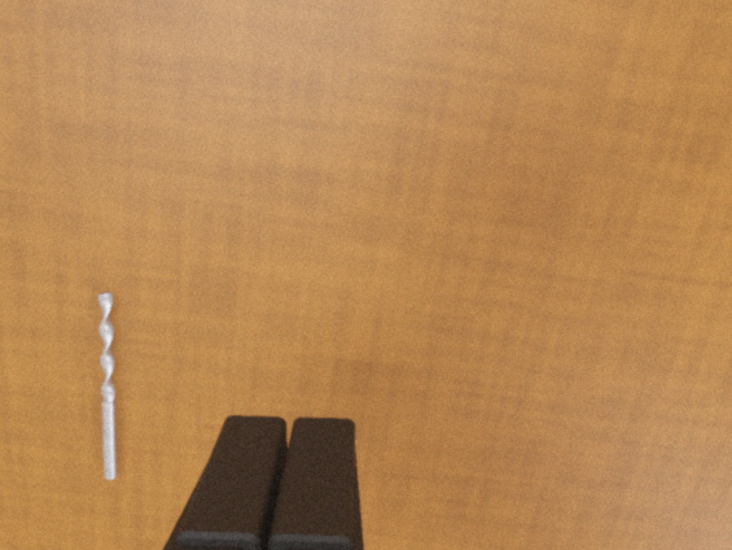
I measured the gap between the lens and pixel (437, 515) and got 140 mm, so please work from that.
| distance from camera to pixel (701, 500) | 140 mm. |
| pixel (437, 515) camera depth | 140 mm. |
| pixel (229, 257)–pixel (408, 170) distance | 41 mm. |
